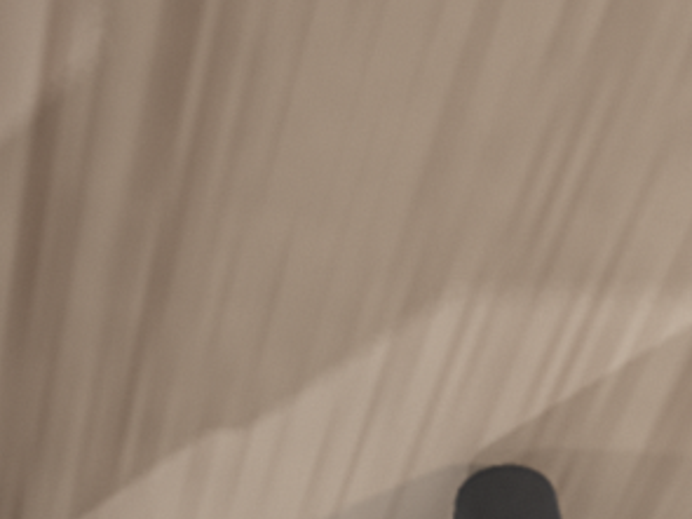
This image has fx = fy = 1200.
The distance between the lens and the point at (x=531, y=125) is 3 in.
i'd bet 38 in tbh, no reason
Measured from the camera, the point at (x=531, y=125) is 3 in away.
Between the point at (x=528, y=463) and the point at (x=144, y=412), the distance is 1.1 in.
